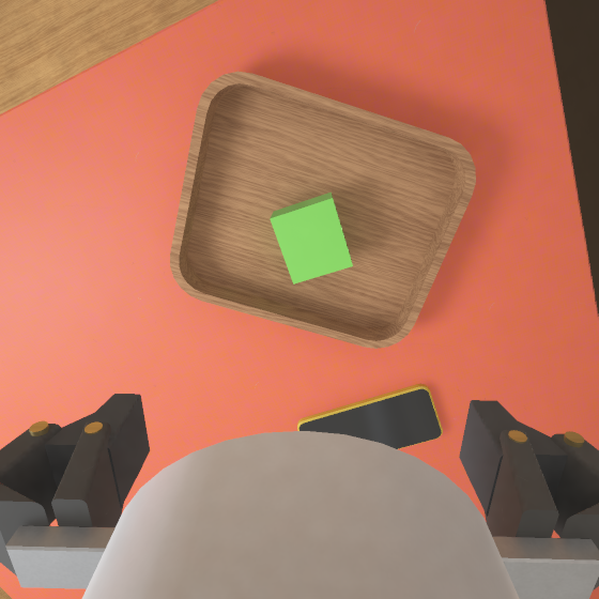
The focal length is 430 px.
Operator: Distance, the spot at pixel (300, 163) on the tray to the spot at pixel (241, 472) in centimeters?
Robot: about 33 cm
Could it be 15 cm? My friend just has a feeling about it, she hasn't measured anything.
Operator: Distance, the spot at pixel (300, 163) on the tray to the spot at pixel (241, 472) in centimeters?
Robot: about 33 cm
